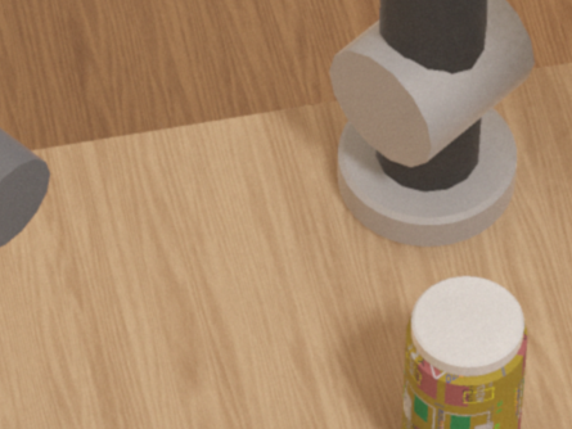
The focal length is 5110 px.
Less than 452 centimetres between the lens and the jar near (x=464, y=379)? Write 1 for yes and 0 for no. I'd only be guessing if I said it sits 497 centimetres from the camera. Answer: 1.
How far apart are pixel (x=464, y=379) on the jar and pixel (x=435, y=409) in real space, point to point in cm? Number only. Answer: 5
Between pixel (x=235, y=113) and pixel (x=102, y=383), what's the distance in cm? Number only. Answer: 129
